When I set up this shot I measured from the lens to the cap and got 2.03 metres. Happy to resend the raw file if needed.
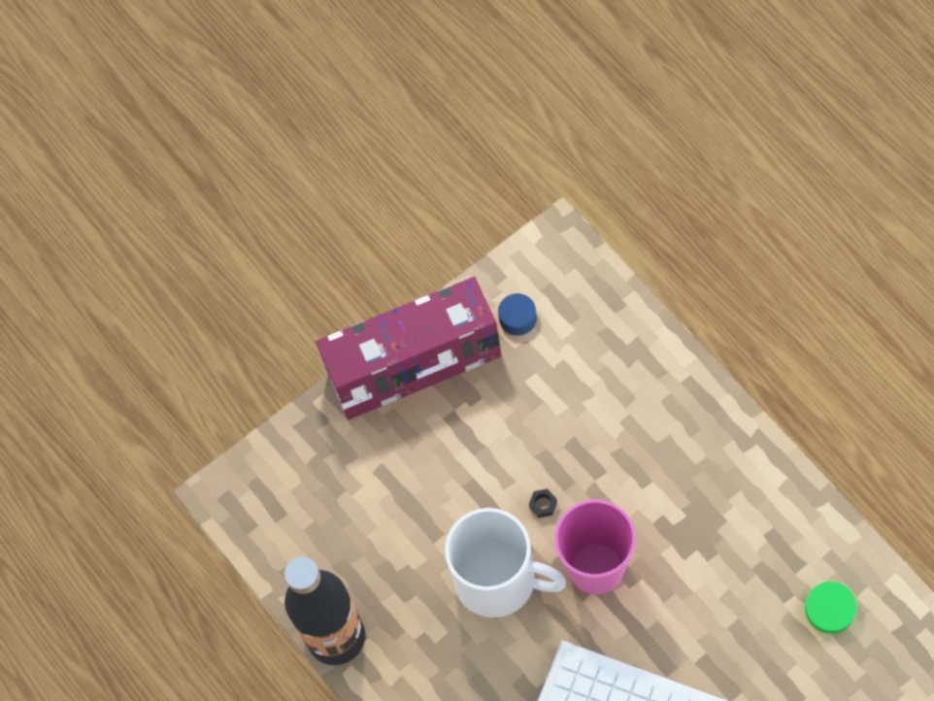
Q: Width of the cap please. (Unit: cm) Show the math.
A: Distance from the camera = 203.0 cm (given)
Edges: (805, 607), (855, 607)
Size in the image = 855 - 805 = 50 px
Focal length: about 2010 px
Real size = distance from the camera * size in the image / focal length = 203.0 * 50 / 2010 = 5.0 cm
